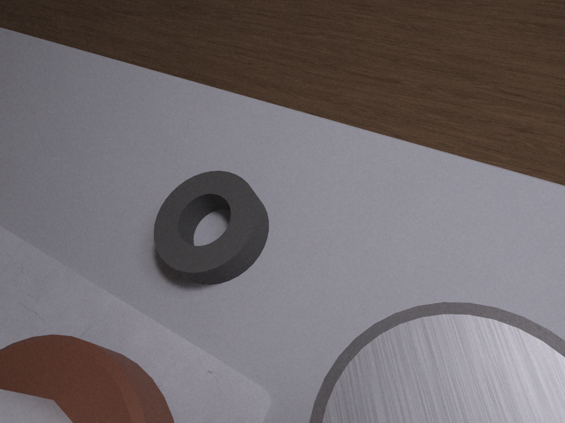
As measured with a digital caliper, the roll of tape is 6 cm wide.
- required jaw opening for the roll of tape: 6 cm
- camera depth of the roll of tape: 26 cm
